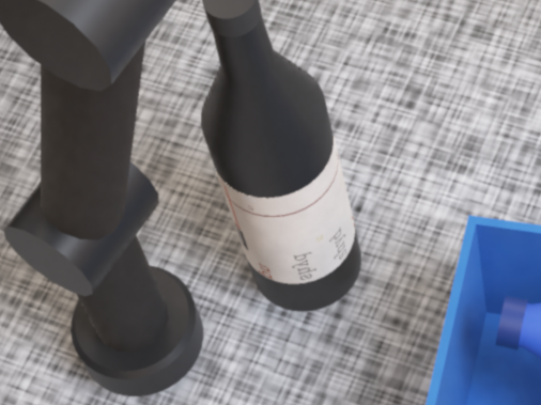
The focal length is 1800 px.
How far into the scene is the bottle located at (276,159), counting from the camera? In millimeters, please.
1052 mm
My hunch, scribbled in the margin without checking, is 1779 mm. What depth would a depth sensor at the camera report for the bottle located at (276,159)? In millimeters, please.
1052 mm
